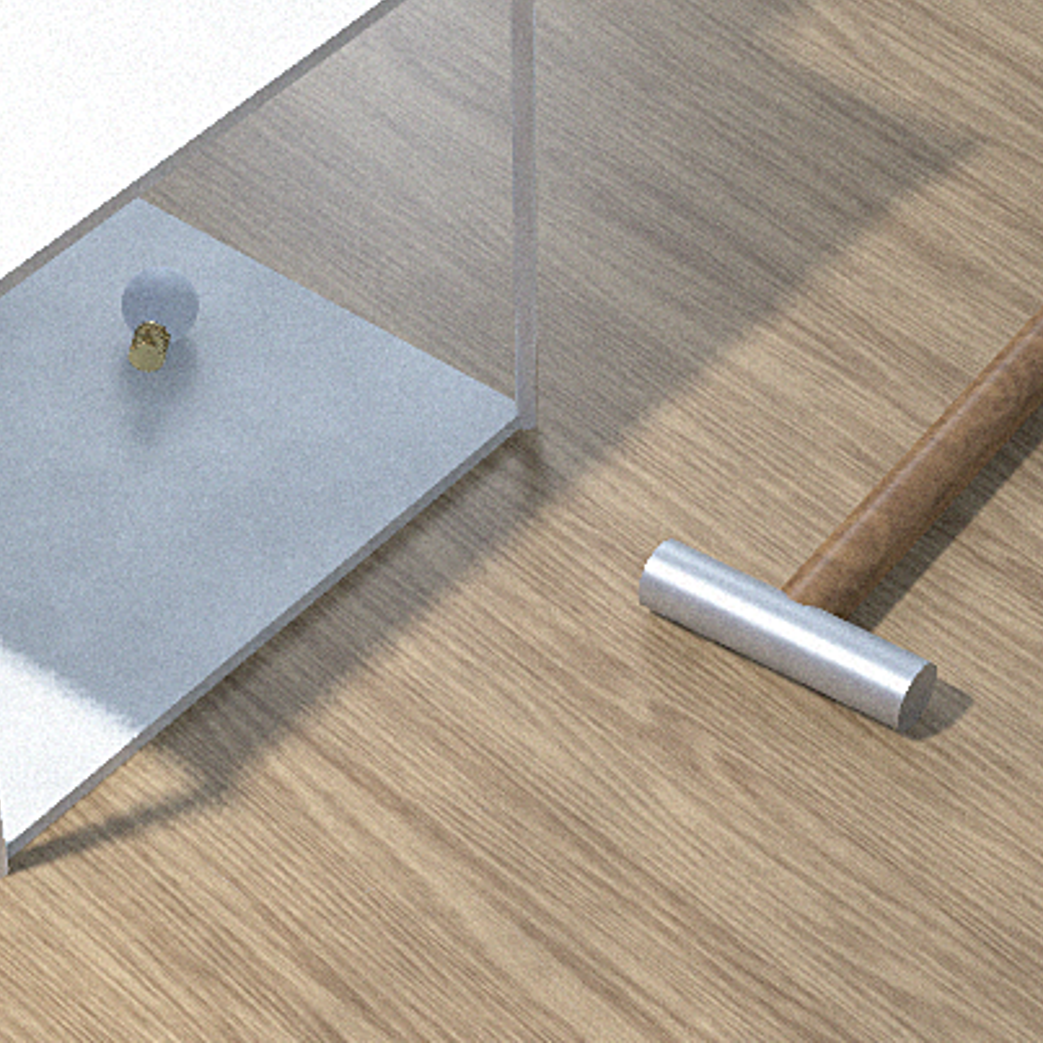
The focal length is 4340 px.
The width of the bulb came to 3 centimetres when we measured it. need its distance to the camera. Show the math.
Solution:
Real size: about 3.0 cm (given)
Edges: (125, 319), (195, 319)
Size in pixels = 195 - 125 = 70 px
Depth = focal length * real size / size in pixels = 4340 * 3.0 / 70 = 186.0 cm
